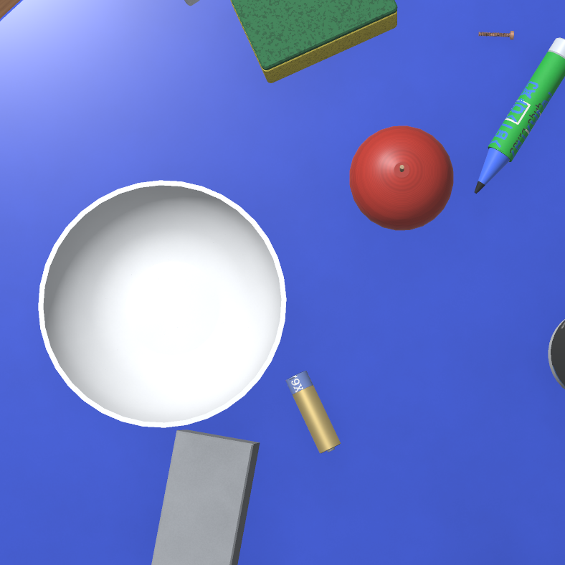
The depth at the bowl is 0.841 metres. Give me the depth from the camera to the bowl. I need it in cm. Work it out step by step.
Distance from the camera ≈ 84.1 cm (your figure)
So the depth is 84.1 cm.
